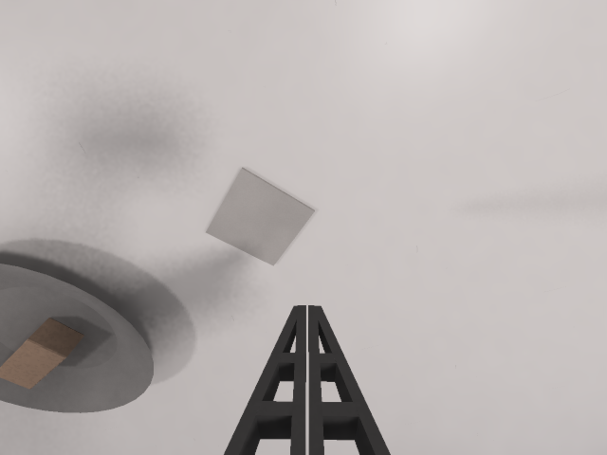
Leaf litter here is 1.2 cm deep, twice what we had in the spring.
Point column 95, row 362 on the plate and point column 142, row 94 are 23.9 cm apart.
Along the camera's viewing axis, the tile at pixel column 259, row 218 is 17.6 cm out.
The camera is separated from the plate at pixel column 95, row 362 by 24.3 cm.
